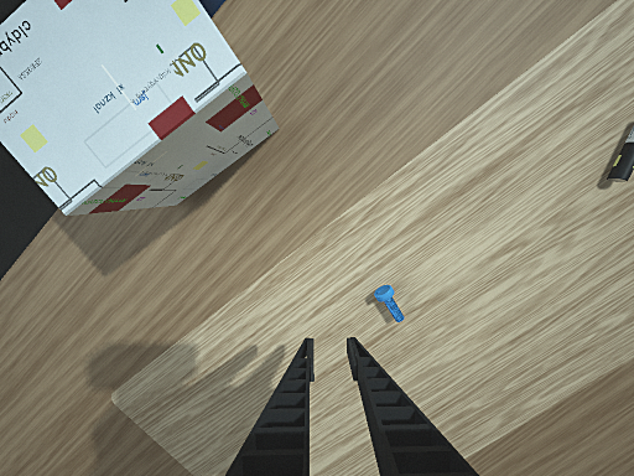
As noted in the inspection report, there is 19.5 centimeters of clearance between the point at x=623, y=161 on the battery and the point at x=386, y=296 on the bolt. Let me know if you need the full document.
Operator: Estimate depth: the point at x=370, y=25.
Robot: Depth: 16.5 centimeters.
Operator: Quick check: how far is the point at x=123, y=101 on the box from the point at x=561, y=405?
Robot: It comes to 38.7 centimeters.
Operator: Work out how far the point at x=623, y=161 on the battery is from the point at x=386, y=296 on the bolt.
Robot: 19.5 centimeters, going by the figure you gave.
